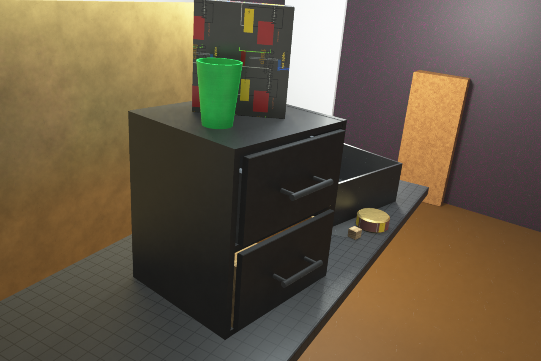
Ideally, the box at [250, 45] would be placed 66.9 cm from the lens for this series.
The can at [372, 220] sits 126 cm from the camera.
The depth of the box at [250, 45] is 86.6 cm.
